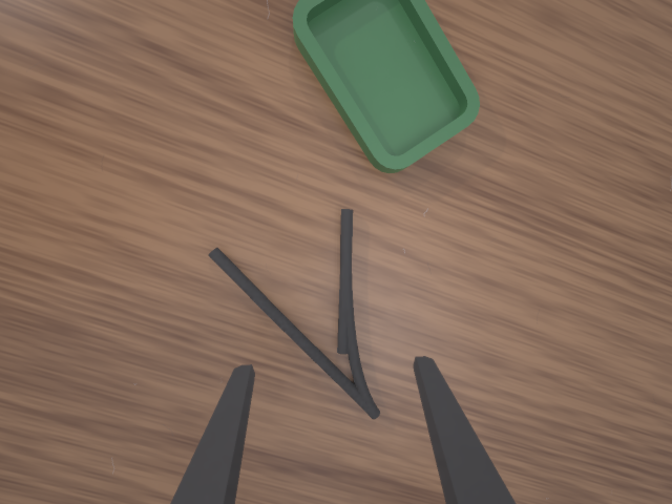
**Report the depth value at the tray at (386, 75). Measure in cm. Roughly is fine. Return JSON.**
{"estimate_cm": 16}

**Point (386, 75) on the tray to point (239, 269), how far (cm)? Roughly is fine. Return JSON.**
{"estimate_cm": 13}

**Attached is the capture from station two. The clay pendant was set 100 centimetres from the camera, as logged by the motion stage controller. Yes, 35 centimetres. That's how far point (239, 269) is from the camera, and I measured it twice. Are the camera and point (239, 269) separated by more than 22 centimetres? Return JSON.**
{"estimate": true}

